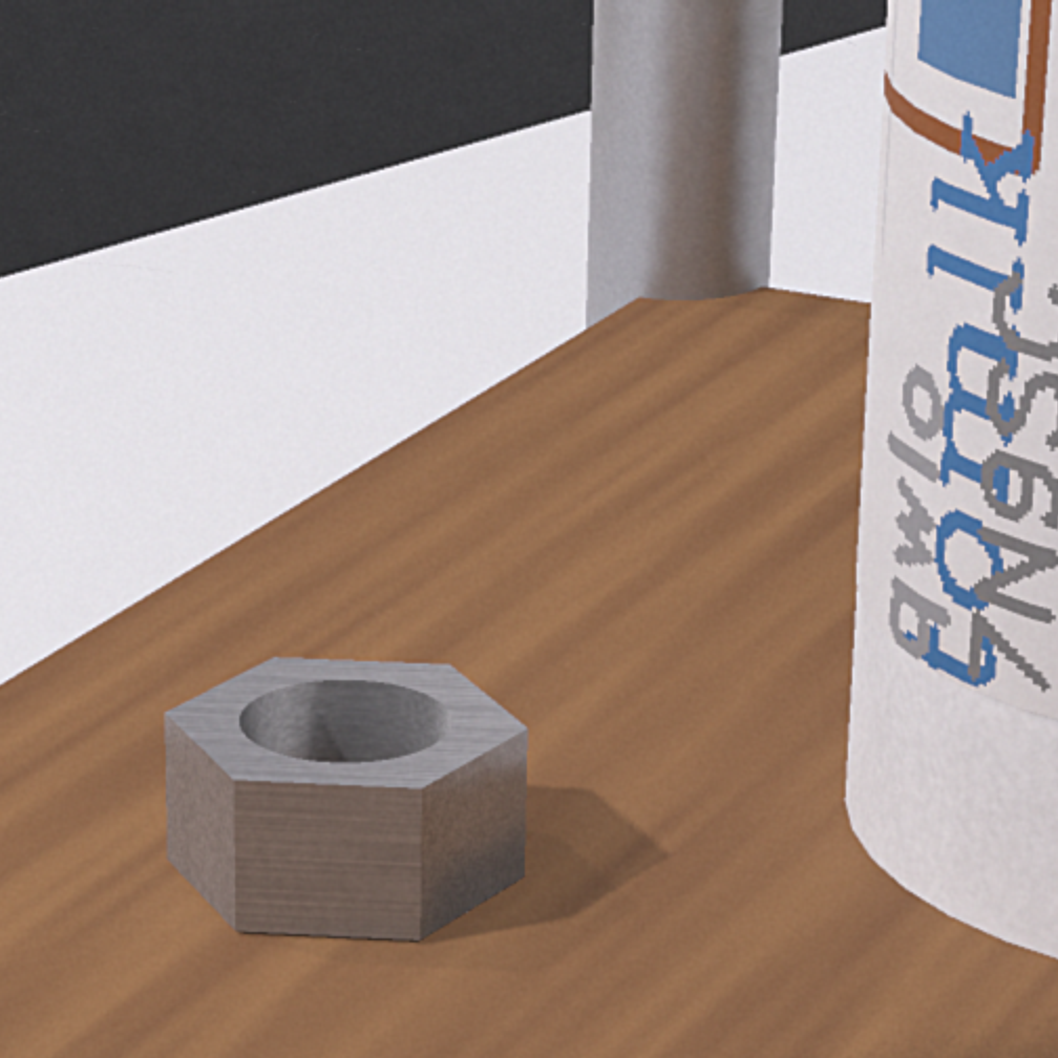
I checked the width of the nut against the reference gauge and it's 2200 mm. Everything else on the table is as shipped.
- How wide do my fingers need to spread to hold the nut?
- I think there's been a mix-up: it looks like 22 mm, not 2200 mm.
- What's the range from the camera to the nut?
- Somewhere near 249 mm.
